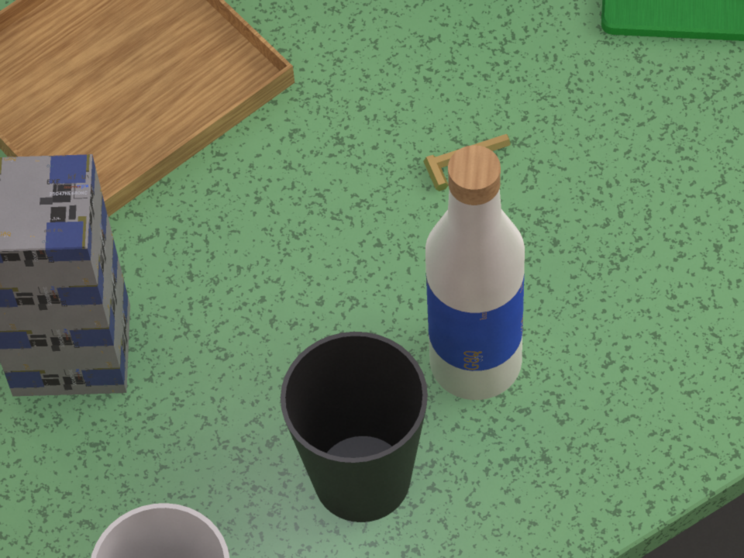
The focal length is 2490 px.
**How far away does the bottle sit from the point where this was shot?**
1.48 m.

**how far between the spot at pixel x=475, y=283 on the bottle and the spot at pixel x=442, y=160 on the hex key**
0.22 m.

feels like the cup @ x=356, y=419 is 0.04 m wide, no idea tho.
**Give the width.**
0.08 m.

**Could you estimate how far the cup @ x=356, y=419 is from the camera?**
1.57 m.

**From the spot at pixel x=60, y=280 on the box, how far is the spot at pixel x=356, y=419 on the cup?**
0.21 m.

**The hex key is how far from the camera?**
1.69 m.

